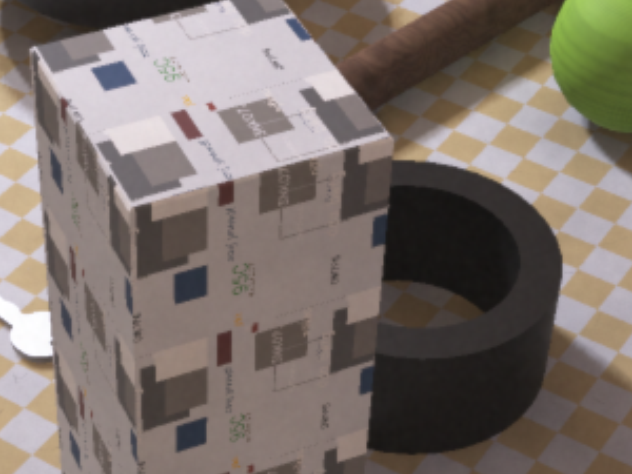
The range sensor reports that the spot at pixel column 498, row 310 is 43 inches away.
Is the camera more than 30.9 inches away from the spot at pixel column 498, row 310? Yes
